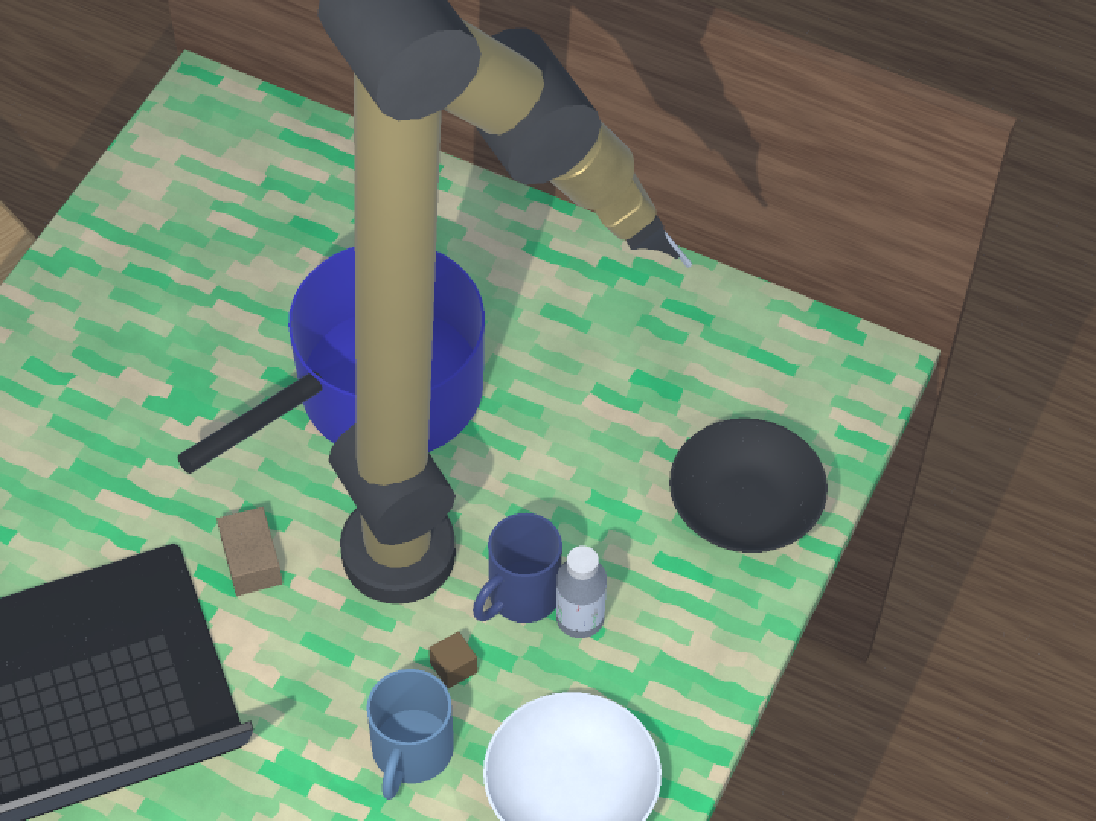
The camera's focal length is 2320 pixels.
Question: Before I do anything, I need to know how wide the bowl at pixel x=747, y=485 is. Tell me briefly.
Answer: The bowl at pixel x=747, y=485: about 0.16m.

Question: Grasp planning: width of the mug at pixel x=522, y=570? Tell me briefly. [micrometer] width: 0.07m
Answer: According to the information above, 0.07m.

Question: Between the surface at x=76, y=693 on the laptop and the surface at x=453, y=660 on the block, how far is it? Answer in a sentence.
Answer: I get 0.39m.

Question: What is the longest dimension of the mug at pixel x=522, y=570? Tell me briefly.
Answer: 0.11m.

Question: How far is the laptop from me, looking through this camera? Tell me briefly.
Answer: Depth: 2.37m.

